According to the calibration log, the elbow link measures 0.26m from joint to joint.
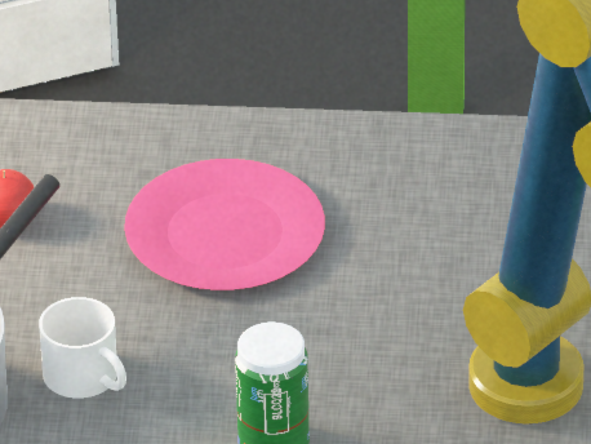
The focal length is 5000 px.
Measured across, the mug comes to 0.08m.
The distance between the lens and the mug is 5.5m.
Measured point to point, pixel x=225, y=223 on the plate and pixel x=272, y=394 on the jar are 0.42m apart.
